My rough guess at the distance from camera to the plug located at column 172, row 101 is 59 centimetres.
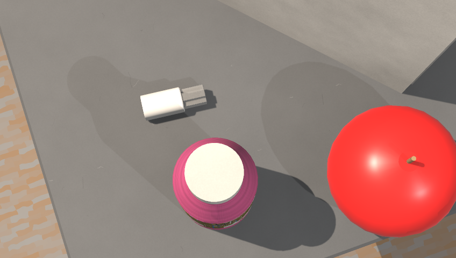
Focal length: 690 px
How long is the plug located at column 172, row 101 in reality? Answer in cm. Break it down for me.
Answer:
Depth ≈ 44.1 cm
Opposite edges: (142, 108), (205, 94)
Size in pixels = sqrt((205 - 142)^2 + (108 - 94)^2) = 65 px
Physical size = depth * size in pixels / focal length = 44.1 * 65 / 690 = 4.2 cm
